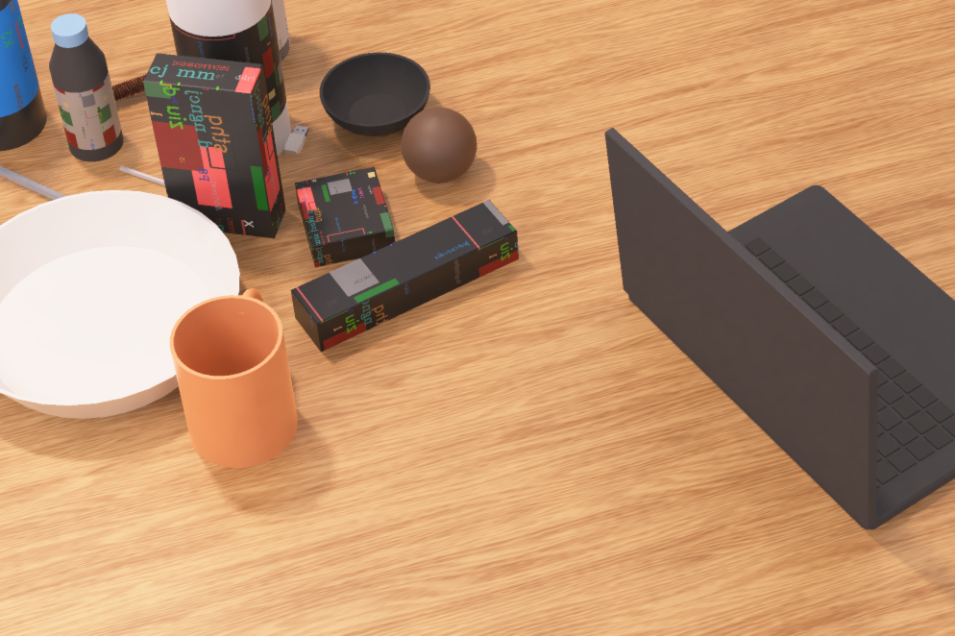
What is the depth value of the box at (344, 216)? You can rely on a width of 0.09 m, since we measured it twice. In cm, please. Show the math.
Physical size = 9.0 cm (given)
Edges: (303, 226), (385, 205)
Apparent size = sqrt((385 - 303)^2 + (226 - 205)^2) = 85 px
Focal length: about 2240 px
Depth = focal length * physical size / apparent size = 2240 * 9.0 / 85 = 237.2 cm
